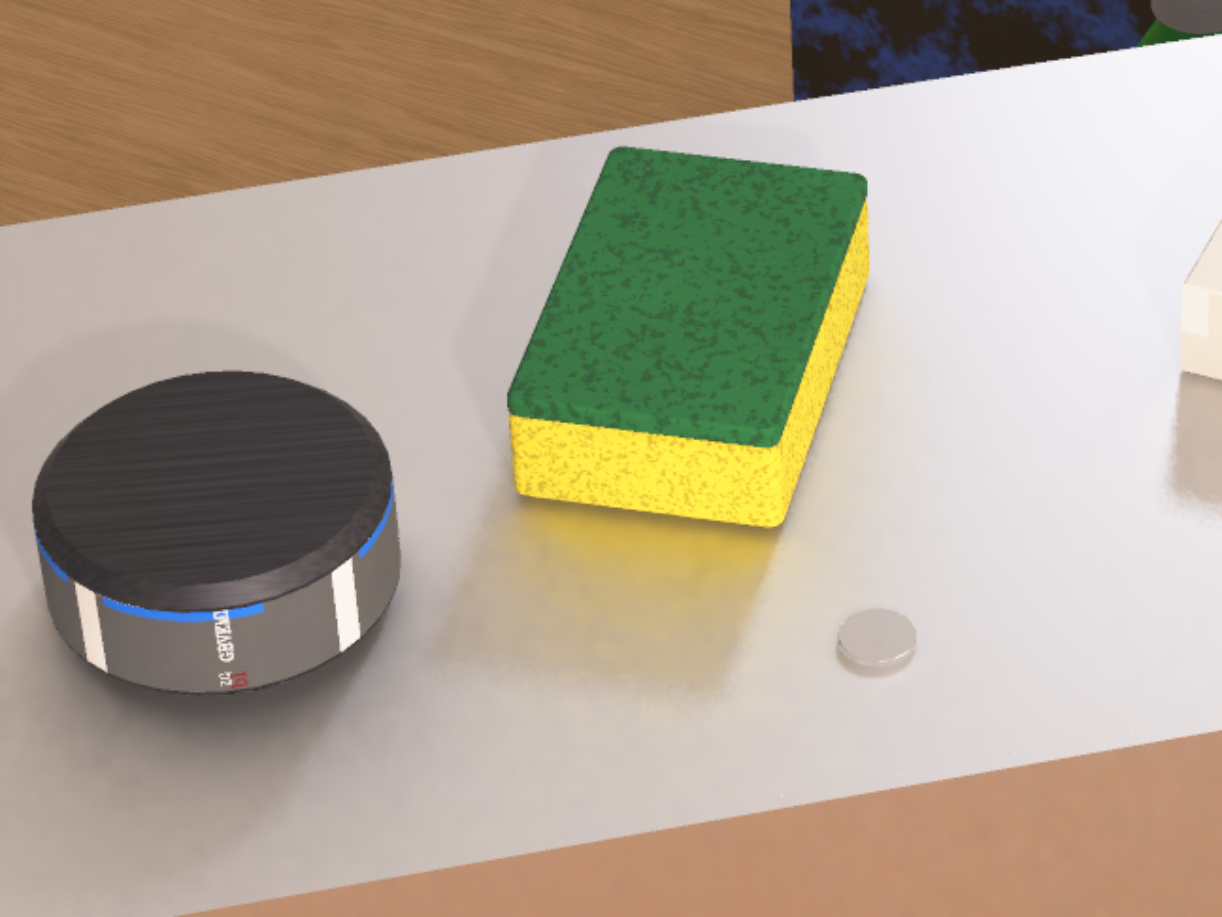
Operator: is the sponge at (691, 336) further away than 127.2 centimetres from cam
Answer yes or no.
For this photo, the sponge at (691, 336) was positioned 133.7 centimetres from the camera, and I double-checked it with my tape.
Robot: Yes
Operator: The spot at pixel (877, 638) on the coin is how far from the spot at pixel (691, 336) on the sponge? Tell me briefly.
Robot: 10.3 centimetres
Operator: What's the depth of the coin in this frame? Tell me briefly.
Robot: 129.1 centimetres.
